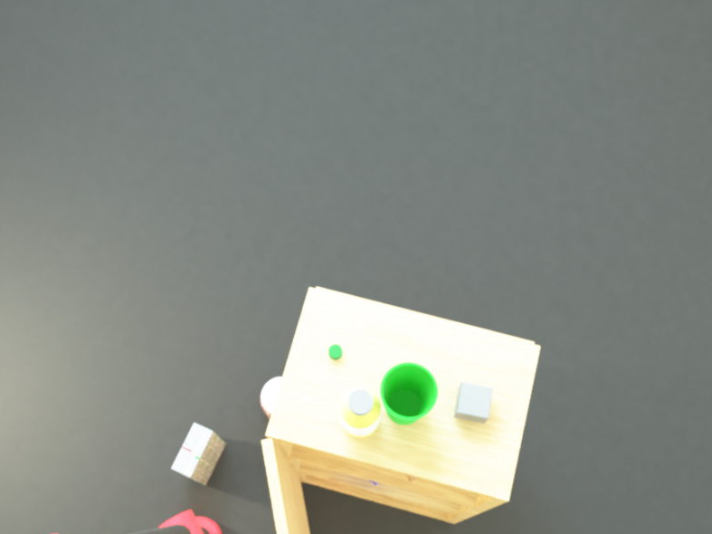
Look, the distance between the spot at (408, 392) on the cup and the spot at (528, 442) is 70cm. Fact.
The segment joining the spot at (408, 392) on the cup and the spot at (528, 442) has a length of 70cm.
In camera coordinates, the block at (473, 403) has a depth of 110cm.
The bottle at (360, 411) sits 101cm from the camera.
